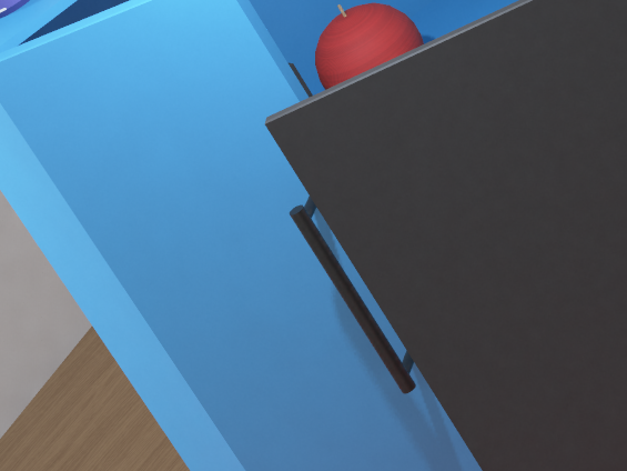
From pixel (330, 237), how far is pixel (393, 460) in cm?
19 centimetres.
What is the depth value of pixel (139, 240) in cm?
214 centimetres.
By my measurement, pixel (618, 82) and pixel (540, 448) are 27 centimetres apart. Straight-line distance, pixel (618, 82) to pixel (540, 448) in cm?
27 centimetres.
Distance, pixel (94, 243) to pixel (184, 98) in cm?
15 centimetres.
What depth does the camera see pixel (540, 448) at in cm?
199 centimetres.
